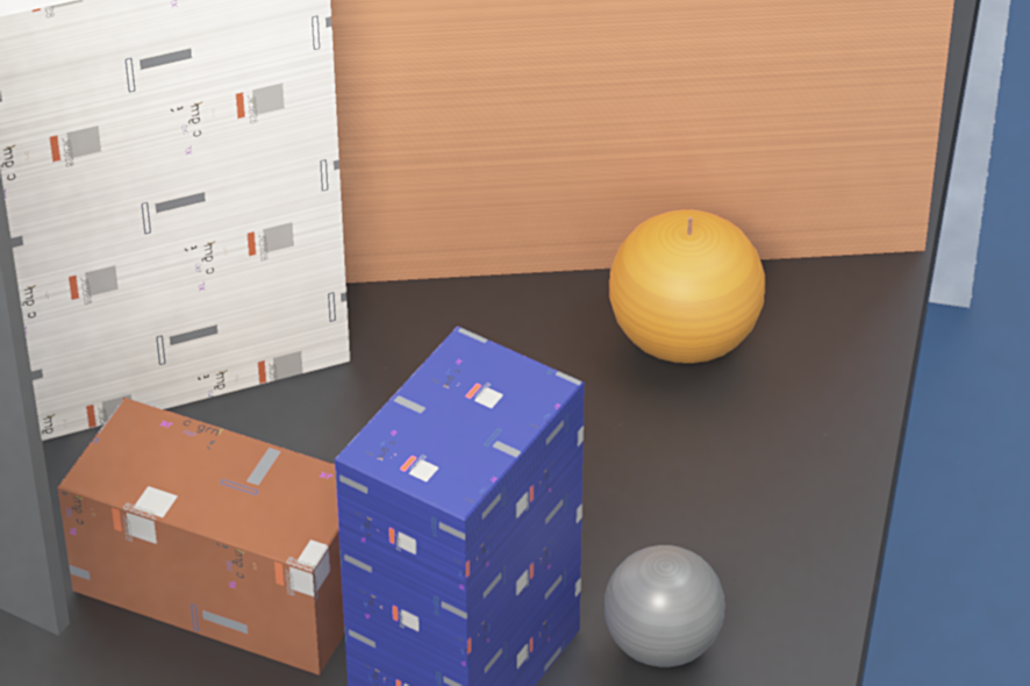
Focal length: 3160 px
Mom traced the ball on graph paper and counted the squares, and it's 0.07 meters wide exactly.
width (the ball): 0.07 meters.
